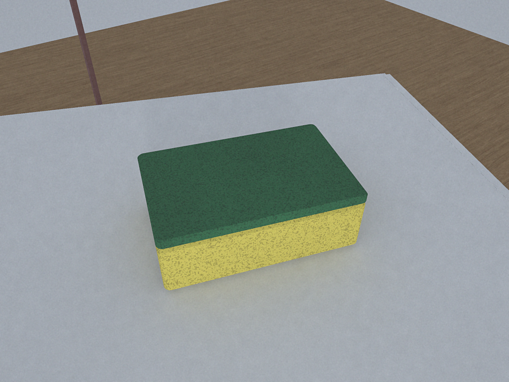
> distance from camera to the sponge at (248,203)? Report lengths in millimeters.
approx. 227 mm
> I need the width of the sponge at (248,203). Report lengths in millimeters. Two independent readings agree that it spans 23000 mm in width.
About 113 mm, going by the photo. Is 23000 mm a typo?
